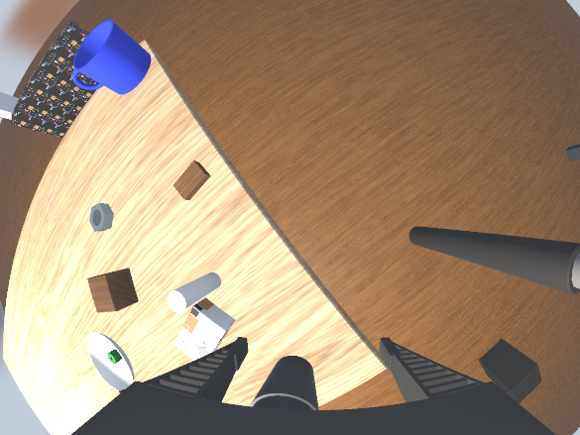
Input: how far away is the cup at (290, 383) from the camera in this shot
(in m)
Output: About 0.206 meters.
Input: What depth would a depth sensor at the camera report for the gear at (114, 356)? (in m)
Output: About 0.3 meters.
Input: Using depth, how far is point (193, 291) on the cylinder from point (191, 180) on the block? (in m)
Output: About 0.13 meters.
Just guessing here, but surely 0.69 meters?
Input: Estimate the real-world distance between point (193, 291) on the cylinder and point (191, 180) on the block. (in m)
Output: About 0.13 meters.
